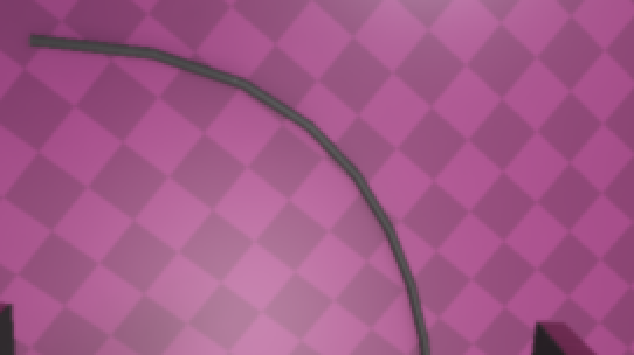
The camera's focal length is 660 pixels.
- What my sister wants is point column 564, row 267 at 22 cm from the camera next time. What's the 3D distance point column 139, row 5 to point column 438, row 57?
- 11.4 cm.
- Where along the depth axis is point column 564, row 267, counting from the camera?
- 29.2 cm.
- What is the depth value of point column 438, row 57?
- 25.9 cm.
